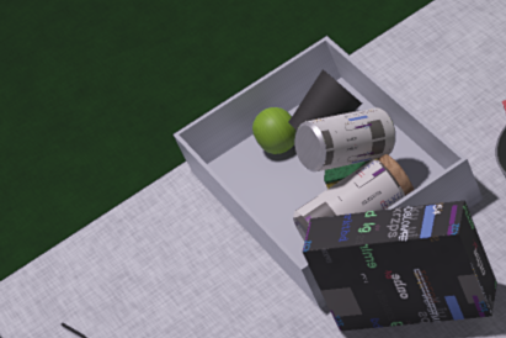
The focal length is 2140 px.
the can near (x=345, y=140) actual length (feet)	0.4
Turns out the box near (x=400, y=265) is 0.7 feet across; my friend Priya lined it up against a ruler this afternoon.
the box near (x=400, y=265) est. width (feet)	0.7
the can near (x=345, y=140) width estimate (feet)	0.2
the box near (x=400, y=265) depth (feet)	8.5
